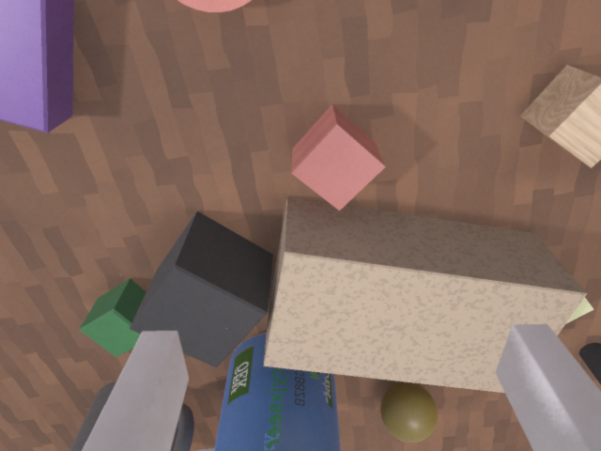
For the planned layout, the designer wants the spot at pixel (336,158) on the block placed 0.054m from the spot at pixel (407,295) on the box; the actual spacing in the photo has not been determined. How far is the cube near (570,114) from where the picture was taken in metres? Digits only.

0.174

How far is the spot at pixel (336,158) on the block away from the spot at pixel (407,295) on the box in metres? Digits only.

0.072

